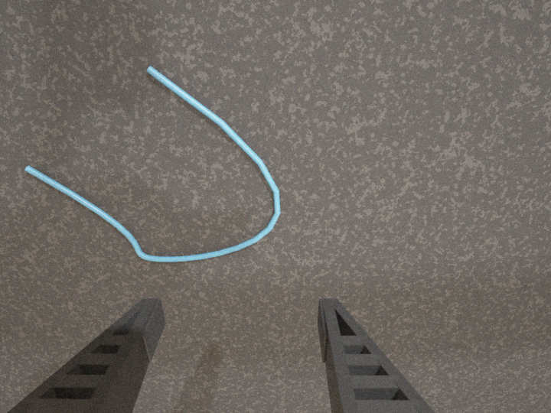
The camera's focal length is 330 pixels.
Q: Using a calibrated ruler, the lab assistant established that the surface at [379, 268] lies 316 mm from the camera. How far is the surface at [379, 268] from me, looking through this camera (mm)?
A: 316 mm
